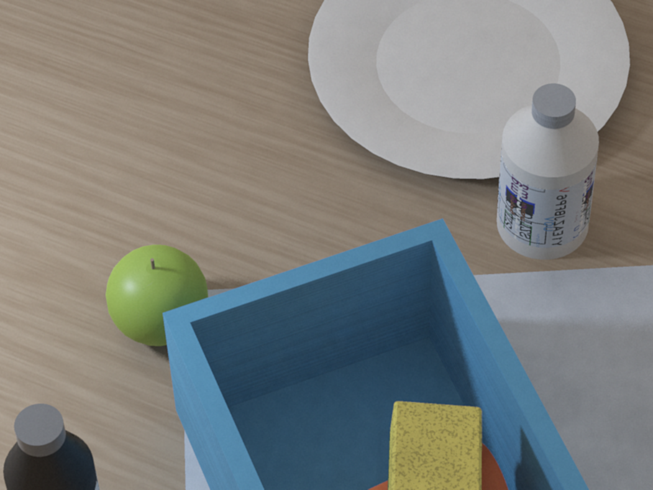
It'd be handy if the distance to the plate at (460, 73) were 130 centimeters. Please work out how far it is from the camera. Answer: Around 179 centimeters.
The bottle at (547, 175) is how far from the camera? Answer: Close to 161 centimeters.
